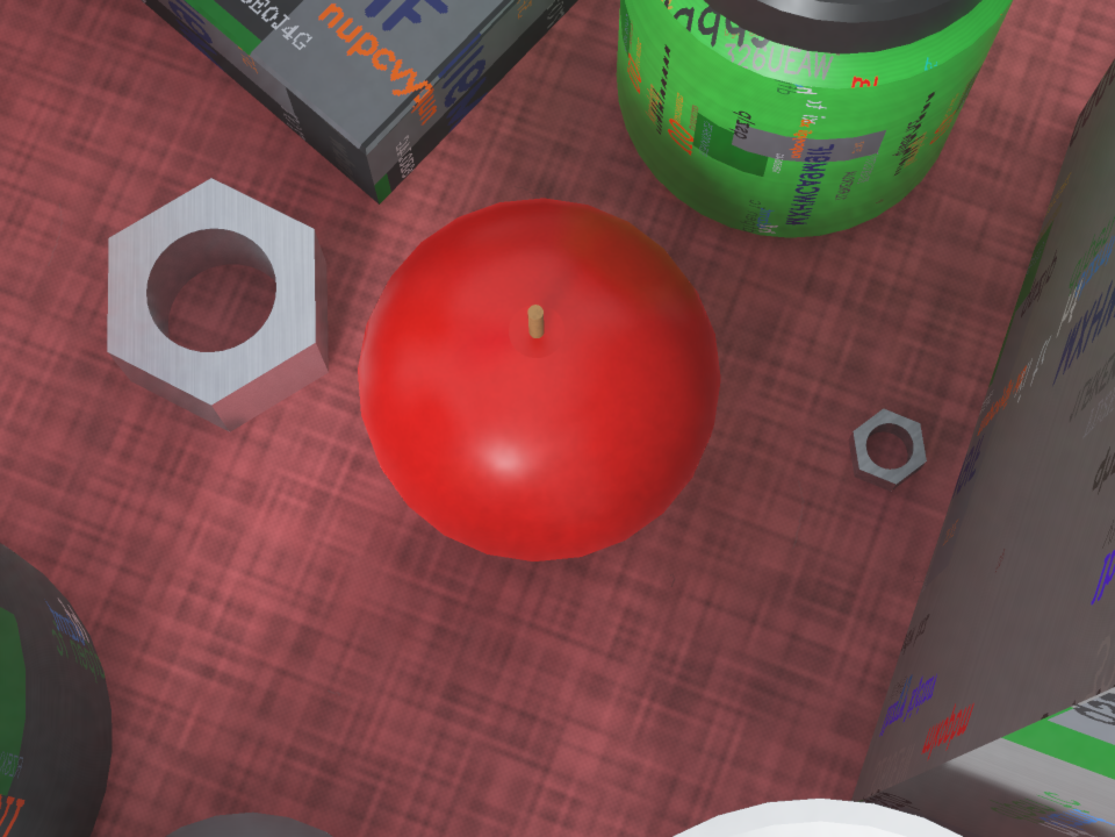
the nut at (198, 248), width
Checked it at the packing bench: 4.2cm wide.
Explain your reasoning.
Physical span = 4.2 cm (from the question)
No estimate is needed, so the answer is 4.2 cm.
